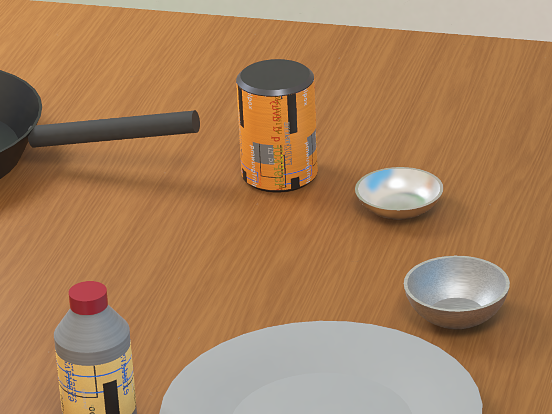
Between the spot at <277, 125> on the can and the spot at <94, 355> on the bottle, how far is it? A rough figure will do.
~42 cm
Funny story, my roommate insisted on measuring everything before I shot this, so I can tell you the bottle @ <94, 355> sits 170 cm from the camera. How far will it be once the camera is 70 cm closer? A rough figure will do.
That would be 100 cm.
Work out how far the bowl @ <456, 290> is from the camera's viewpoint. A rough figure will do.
190 cm.
